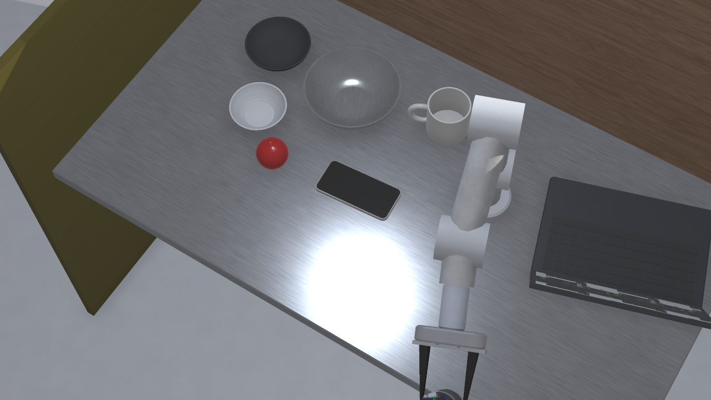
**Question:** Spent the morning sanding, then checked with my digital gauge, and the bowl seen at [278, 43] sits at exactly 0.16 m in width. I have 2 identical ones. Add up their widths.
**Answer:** 0.32 m.

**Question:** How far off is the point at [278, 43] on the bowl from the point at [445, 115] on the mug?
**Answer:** About 0.46 m.

